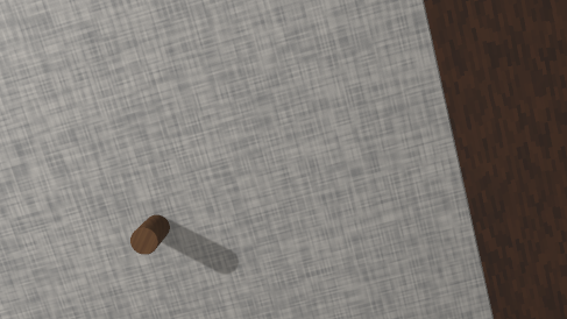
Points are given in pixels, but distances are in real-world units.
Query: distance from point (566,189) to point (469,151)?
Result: ~28.1 cm
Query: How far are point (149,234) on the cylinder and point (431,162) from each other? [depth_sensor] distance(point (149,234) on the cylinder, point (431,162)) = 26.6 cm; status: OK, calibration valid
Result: 26.6 cm
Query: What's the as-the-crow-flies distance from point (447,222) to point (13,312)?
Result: ~43.9 cm
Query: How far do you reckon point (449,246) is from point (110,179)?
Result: ~33.3 cm
